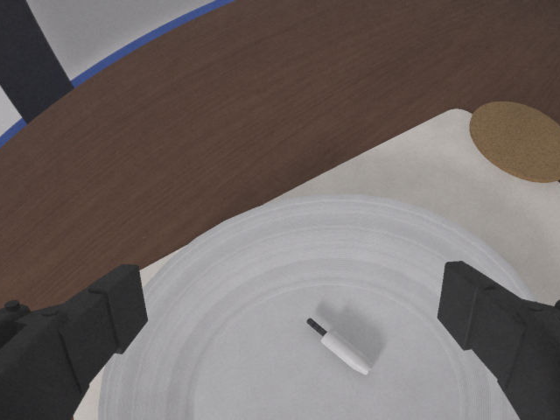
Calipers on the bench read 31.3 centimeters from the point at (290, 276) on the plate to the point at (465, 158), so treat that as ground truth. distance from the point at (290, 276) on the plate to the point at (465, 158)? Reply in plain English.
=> I get 31.3 centimeters.
